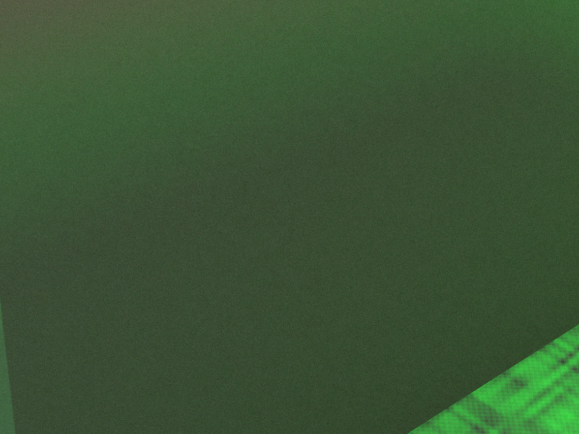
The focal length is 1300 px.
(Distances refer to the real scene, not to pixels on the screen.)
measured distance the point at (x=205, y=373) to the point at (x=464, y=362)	0.083 m
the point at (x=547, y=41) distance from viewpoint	0.252 m
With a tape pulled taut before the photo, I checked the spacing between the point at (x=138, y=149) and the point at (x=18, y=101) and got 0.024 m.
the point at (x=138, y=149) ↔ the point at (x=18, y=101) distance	0.024 m
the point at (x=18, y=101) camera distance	0.171 m
